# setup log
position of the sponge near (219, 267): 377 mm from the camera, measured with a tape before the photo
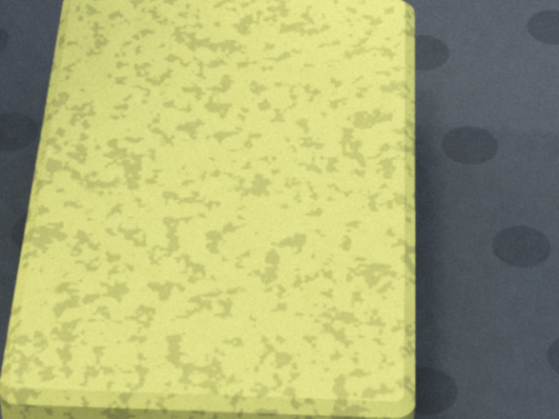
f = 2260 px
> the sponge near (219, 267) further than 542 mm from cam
No
